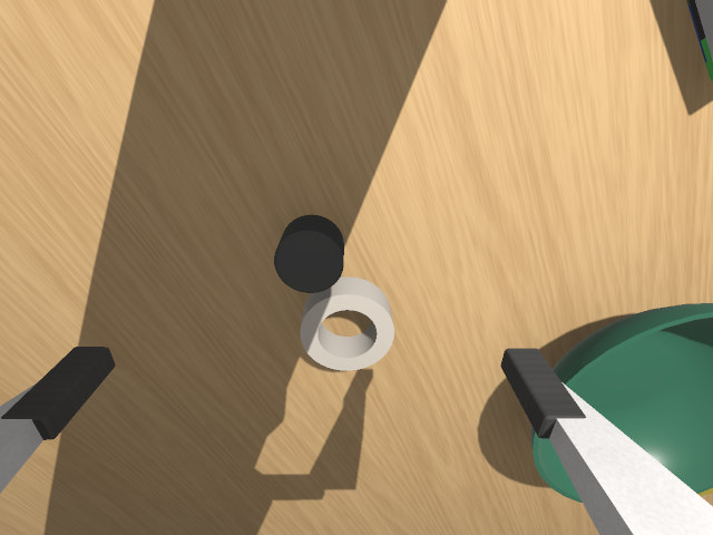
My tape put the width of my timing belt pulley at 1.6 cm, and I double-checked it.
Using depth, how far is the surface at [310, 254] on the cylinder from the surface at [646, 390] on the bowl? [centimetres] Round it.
25
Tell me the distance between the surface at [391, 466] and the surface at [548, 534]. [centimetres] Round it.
18
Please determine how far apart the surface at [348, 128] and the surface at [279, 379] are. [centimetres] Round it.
16
